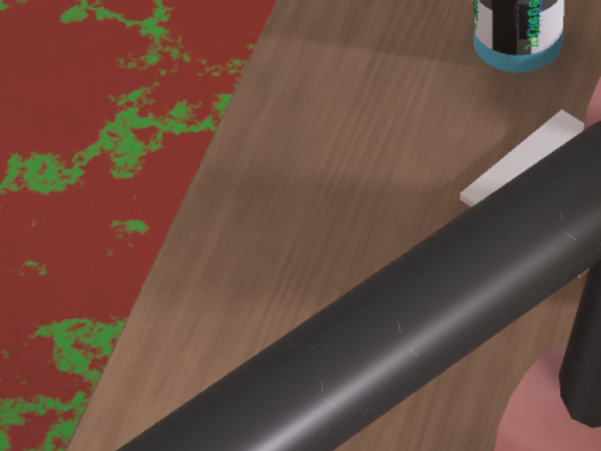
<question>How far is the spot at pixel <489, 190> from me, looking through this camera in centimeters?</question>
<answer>~142.7 cm.</answer>
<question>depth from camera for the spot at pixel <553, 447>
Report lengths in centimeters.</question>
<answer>~112.1 cm.</answer>
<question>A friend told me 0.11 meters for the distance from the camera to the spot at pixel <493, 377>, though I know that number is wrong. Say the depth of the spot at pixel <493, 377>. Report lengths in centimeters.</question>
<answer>~133.8 cm.</answer>
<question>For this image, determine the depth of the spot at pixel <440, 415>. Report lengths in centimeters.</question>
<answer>~132.3 cm.</answer>
